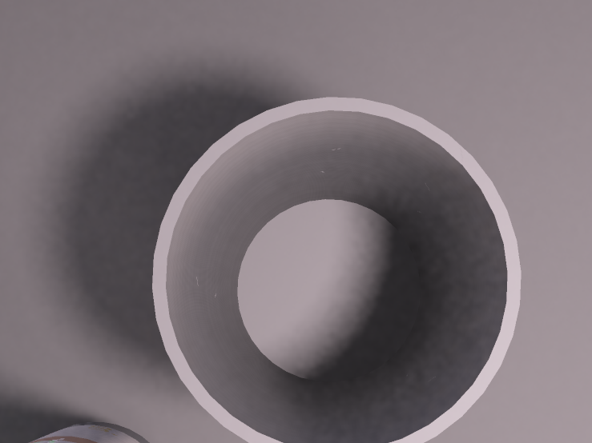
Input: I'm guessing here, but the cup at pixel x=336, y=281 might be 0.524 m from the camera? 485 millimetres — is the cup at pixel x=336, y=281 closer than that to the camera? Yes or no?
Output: Yes
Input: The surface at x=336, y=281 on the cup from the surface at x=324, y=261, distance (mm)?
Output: 6
